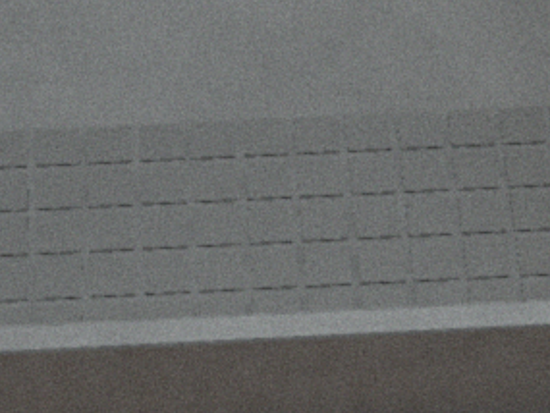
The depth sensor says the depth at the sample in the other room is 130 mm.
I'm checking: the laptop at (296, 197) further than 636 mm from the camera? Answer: yes
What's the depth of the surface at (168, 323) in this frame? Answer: 703 mm
